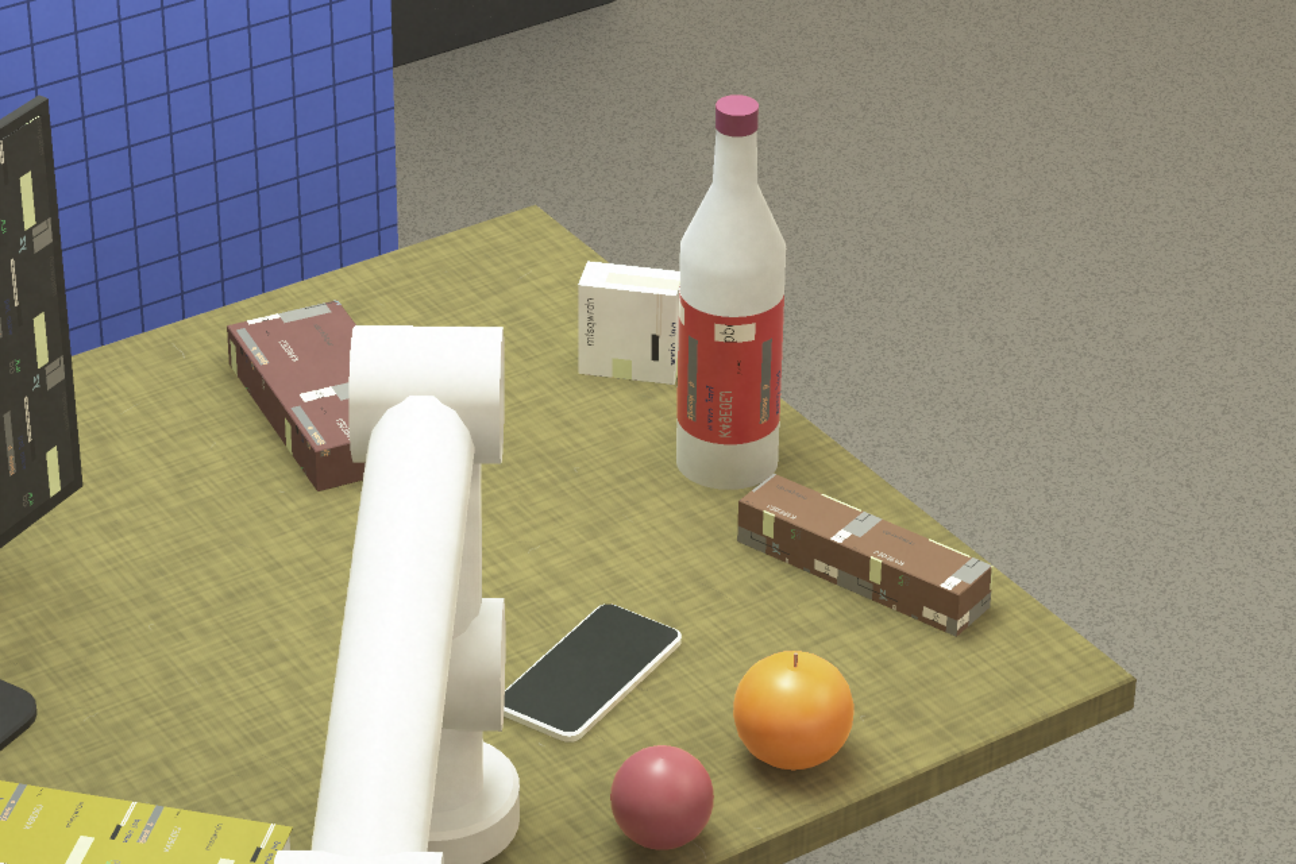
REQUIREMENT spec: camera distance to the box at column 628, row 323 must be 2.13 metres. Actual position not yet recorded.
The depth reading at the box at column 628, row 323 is 2.81 metres.
